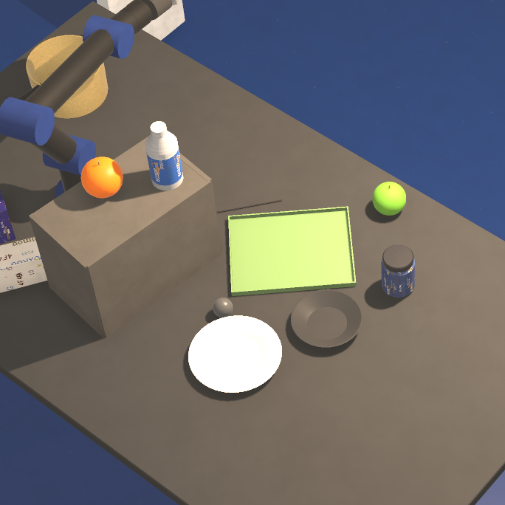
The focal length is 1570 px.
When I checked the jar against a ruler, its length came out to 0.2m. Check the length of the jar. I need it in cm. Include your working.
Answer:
True span = 20.0 cm (given)
Answer: 20.0 cm
